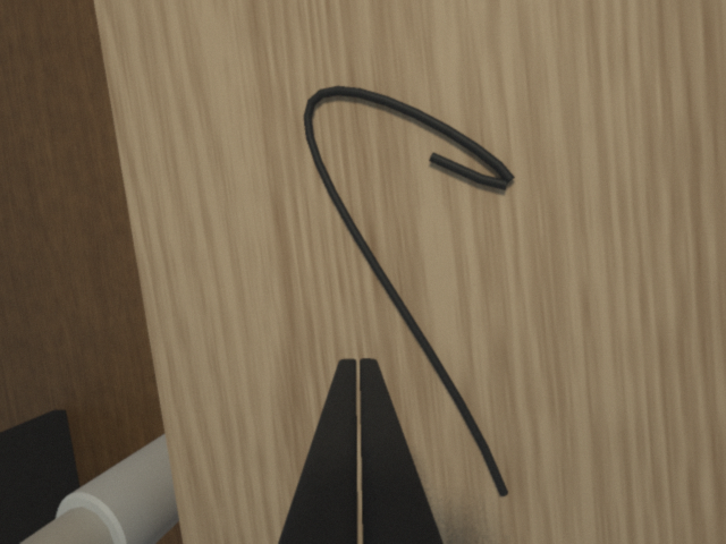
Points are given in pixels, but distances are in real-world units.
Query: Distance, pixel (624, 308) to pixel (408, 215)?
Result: About 5 in apart.
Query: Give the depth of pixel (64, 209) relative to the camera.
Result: Close to 54 in.
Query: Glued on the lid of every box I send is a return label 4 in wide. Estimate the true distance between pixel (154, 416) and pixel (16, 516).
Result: Estimated: 22 in.
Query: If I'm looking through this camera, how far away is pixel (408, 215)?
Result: Maybe 10 in.
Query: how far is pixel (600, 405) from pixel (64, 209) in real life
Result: Around 67 in, point to point.
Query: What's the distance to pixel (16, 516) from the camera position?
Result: 51 in, roughly.
